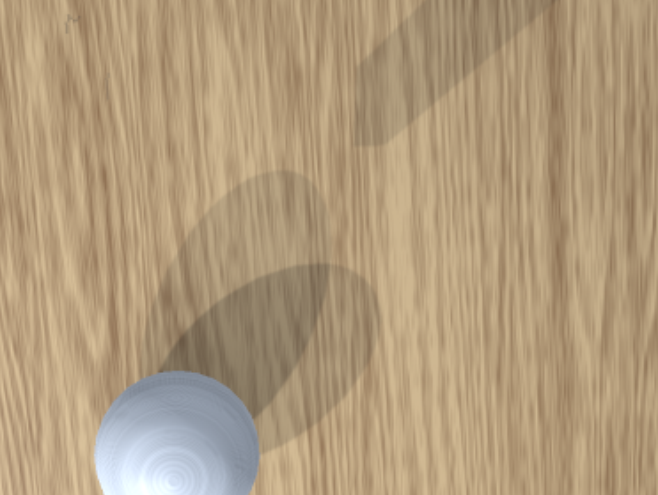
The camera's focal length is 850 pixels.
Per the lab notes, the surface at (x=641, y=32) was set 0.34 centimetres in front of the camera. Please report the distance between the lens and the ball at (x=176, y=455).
19.4 centimetres
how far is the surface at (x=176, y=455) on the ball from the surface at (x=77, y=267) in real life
6.5 centimetres
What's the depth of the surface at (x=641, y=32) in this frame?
About 24.4 centimetres, going by the photo. Is 0.34 centimetres a typo?
